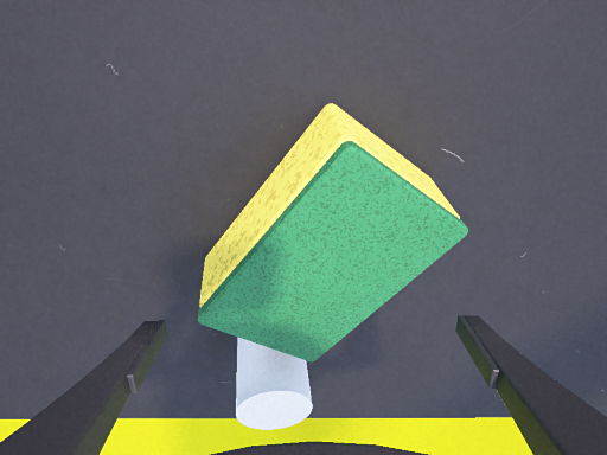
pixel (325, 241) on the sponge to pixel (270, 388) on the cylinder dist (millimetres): 82
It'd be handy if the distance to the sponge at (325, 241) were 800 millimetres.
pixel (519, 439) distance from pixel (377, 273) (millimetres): 749
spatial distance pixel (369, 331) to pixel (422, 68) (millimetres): 147
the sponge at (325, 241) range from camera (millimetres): 127
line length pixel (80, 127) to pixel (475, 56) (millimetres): 139
